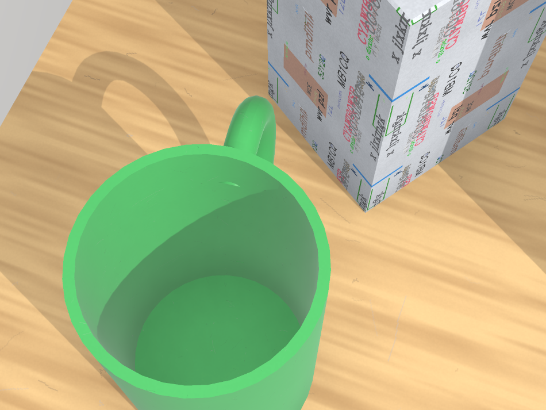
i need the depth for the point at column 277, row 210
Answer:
0.244 m
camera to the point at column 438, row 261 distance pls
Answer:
0.326 m
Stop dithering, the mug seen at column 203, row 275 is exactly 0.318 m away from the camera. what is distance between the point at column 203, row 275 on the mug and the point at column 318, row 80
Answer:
0.083 m
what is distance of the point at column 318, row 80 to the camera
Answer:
0.297 m
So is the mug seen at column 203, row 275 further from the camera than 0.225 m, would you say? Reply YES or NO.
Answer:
YES
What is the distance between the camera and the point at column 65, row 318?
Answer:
0.318 m
